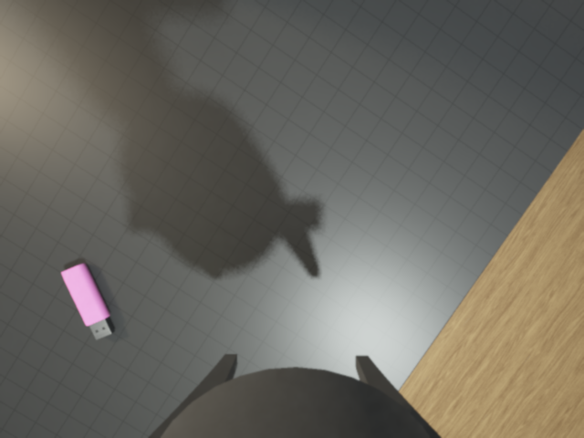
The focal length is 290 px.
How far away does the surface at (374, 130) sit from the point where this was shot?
That's 204 millimeters.

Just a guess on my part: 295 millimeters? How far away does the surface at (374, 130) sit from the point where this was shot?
About 204 millimeters from the camera.

